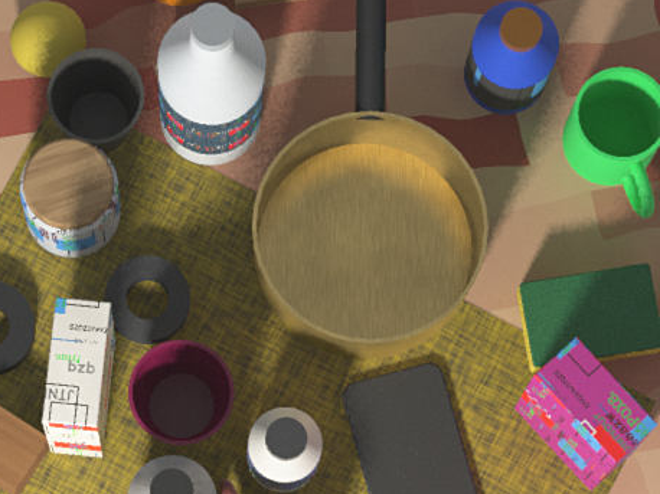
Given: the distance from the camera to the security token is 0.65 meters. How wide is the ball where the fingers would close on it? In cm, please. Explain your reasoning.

Distance from the camera ≈ 297.1 cm
Opposite edges: (17, 59), (74, 12)
Size in the image = √((74 − 17)² + (59 − 12)²) = 74 px
Focal length ≈ 4020 px
Actual size = distance from the camera × size in the image / focal length = 297.1 × 74 / 4020 = 5.5 cm
